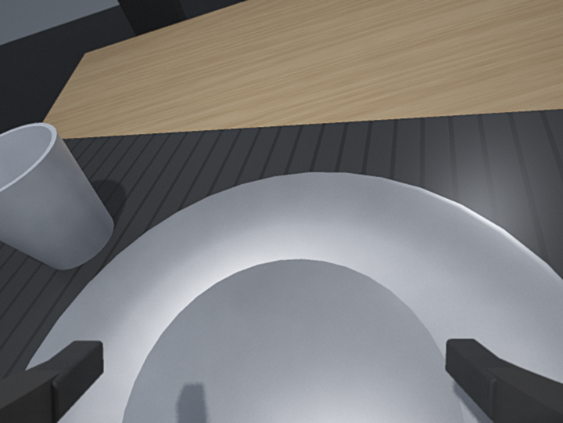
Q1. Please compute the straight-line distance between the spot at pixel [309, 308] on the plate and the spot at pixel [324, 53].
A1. It's about 28.2 centimeters.

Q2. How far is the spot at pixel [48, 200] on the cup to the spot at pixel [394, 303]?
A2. About 20 centimeters apart.

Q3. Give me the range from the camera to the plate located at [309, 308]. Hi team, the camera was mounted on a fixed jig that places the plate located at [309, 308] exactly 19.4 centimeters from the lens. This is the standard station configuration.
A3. Using the given value, 19.4 centimeters.

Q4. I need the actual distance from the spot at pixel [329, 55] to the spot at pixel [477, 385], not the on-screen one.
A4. 35.8 centimeters

